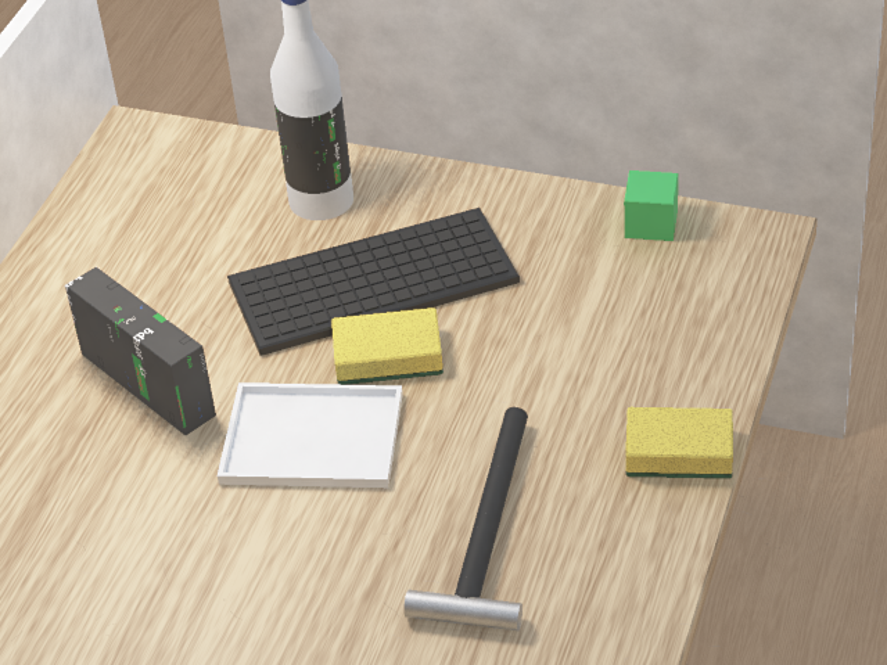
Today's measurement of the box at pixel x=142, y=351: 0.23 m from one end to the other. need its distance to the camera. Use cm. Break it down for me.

Real span = 23.0 cm (as stated)
Opposite edges: (67, 291), (214, 407)
Span in pixels = √((214 - 67)² + (407 - 291)²) = 187 px
Focal length ≈ 2170 px
Distance from the camera = focal length · real span / span in pixels = 2170 · 23.0 / 187 = 266.9 cm
